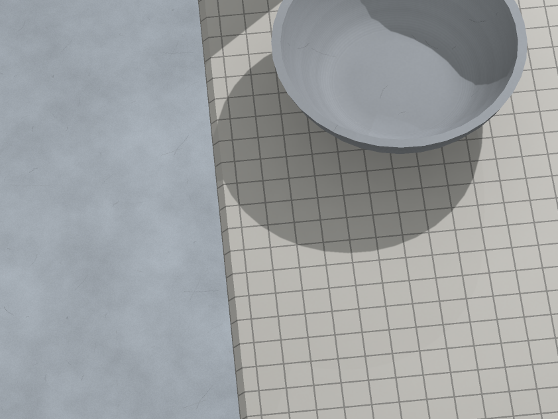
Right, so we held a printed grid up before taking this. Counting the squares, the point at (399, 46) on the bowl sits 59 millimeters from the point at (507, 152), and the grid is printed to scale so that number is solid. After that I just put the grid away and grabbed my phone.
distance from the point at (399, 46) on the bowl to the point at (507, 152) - 59 millimeters
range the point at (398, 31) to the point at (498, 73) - 47 millimeters
